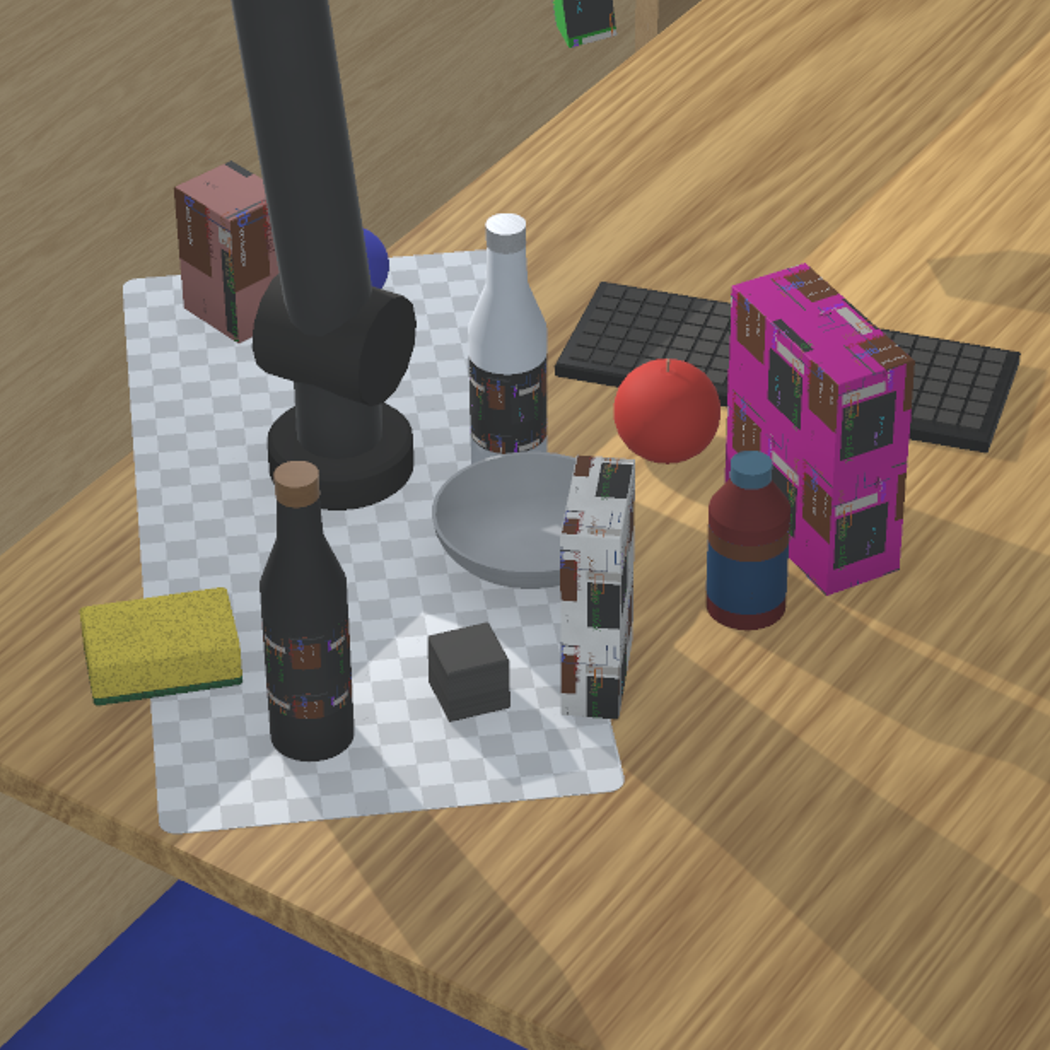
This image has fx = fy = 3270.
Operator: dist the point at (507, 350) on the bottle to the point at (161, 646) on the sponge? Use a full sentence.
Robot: Measured point to point, the point at (507, 350) on the bottle and the point at (161, 646) on the sponge are 0.35 m apart.
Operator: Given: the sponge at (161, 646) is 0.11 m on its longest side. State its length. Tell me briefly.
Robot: Along its longest axis, the sponge at (161, 646) measures 0.11 m.
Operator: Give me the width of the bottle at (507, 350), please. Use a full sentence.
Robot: The span of the bottle at (507, 350) from edge to edge is 0.06 m.
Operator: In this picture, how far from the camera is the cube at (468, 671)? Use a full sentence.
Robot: The range from the camera to the cube at (468, 671) is 2.34 m.
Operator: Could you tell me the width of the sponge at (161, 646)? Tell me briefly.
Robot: The width of the sponge at (161, 646) is 0.08 m.
